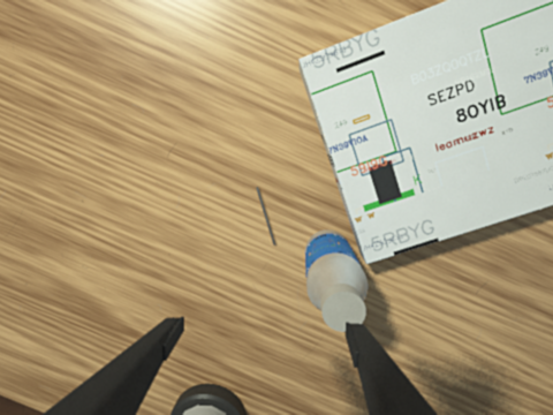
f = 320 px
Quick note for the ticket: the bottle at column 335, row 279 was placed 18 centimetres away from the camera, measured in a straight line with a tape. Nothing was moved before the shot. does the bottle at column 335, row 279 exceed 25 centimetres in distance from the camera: No
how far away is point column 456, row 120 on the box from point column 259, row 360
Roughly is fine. ~25 centimetres
